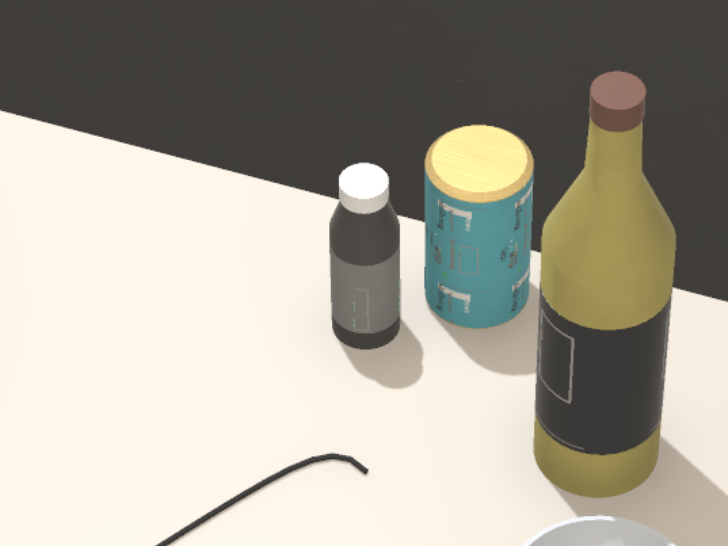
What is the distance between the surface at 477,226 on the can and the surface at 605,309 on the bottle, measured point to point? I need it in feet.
0.5
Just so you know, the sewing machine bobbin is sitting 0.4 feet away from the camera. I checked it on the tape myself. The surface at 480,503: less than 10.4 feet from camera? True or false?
True.
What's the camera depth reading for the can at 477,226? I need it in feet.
6.6
